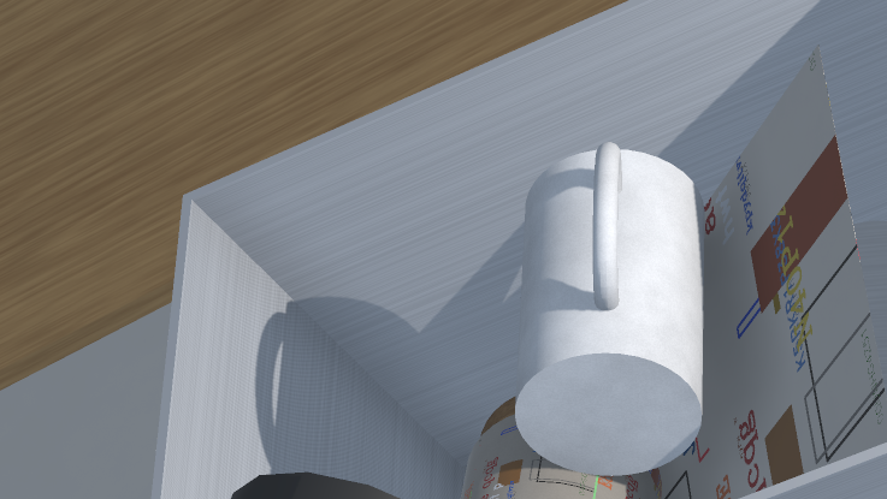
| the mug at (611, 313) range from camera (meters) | 1.77 |
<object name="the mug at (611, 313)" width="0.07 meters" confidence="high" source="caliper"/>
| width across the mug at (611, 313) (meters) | 0.07 |
